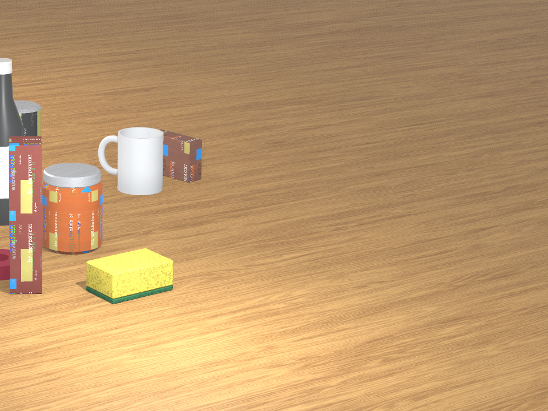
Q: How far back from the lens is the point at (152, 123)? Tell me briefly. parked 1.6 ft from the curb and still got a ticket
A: Roughly 9.6 ft.
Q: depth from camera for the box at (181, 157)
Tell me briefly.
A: Roughly 8.4 ft.
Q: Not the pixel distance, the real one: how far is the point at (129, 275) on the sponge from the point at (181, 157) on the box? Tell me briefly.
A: About 1.8 ft.
